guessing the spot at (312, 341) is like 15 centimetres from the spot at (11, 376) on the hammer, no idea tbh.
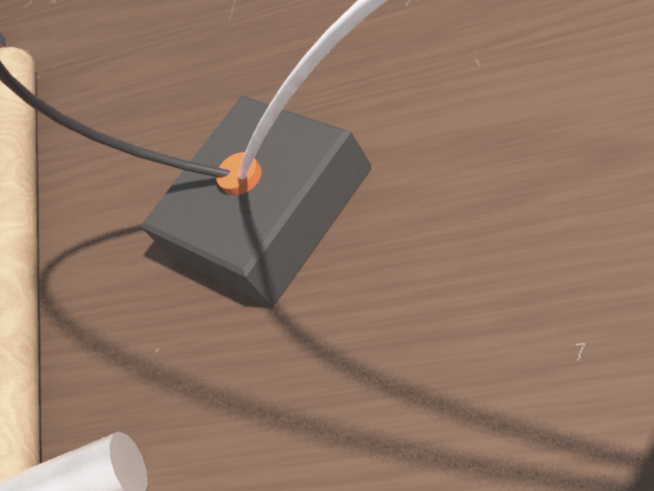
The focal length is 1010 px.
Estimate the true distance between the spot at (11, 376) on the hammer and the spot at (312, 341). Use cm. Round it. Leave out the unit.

13

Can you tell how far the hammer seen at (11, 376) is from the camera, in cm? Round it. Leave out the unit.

43

